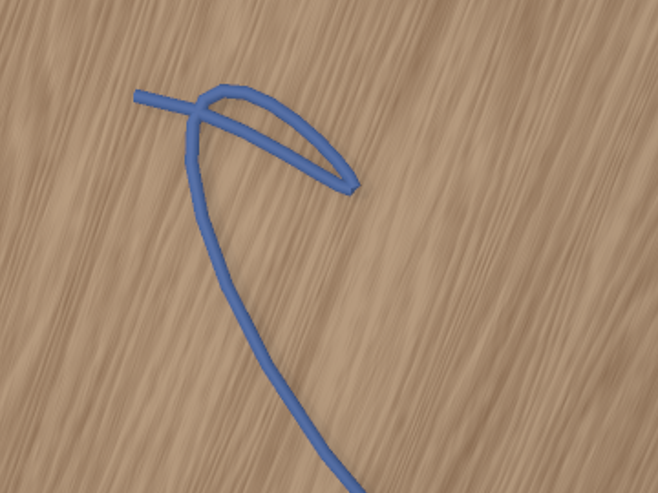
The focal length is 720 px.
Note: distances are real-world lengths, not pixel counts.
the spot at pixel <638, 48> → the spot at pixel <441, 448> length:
183 mm
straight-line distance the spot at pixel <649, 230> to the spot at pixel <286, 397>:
165 mm
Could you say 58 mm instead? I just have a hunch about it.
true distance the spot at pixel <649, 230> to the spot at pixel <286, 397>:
165 mm
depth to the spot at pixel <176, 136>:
297 mm
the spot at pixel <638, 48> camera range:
288 mm
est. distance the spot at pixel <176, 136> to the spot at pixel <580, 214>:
169 mm
